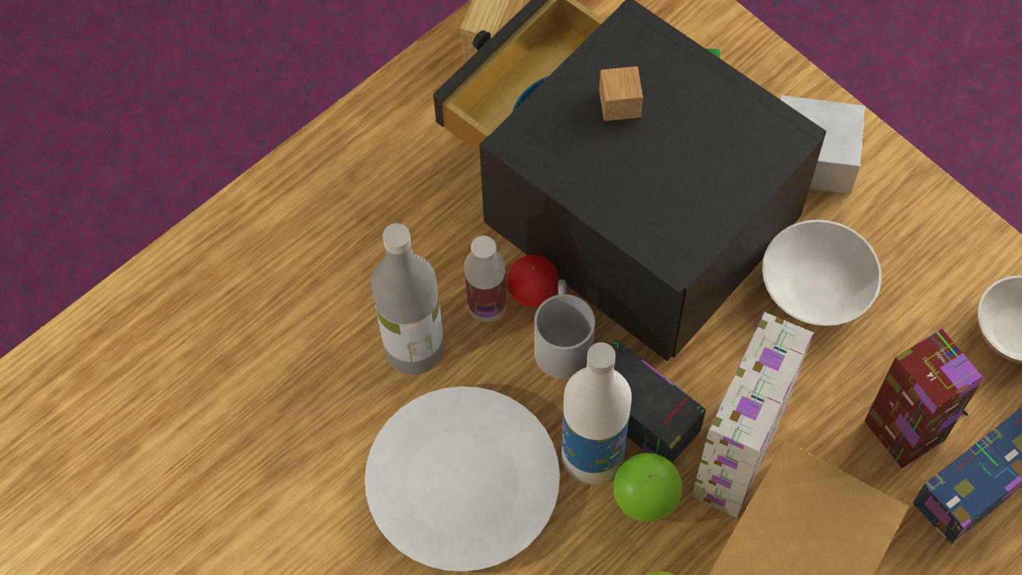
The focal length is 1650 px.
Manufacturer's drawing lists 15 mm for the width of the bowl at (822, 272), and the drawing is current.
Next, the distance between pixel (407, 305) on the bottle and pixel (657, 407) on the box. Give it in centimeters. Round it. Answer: 33 centimeters.
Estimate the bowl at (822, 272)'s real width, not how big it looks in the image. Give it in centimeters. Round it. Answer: I think there's been a mix-up: it looks like 15 centimeters, not 15 mm.
